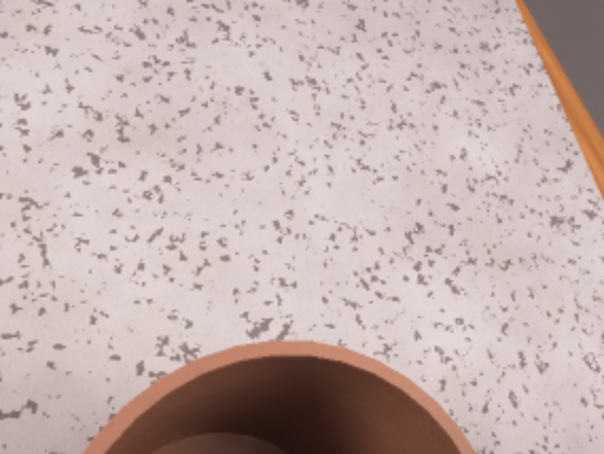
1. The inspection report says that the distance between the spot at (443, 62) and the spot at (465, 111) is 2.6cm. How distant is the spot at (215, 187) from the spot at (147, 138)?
2.8cm
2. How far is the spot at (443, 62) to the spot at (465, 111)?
2.6cm
